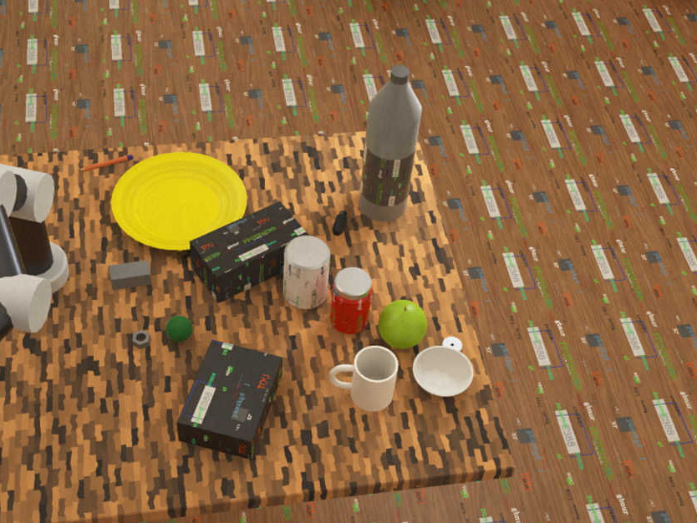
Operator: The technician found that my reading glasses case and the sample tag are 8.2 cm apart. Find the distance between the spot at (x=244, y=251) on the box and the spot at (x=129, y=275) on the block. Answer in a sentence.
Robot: It's about 19 cm.
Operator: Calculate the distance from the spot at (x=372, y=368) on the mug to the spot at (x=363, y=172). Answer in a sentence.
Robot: The distance is about 38 cm.
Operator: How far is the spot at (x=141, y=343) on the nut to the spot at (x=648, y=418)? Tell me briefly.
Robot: Approximately 136 cm.
